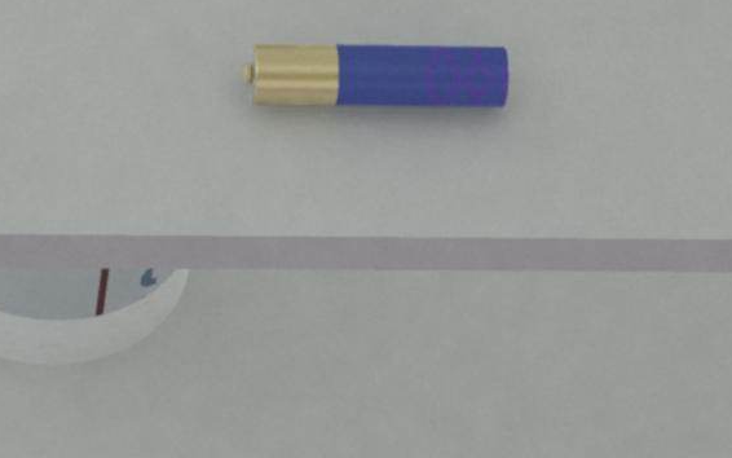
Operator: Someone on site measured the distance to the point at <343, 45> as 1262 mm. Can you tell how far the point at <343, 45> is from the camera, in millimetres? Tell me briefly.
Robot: The depth is 1262 mm.
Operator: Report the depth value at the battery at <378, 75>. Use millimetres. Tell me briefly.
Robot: 1259 mm.
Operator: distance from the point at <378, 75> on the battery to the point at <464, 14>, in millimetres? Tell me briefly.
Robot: It comes to 31 mm.
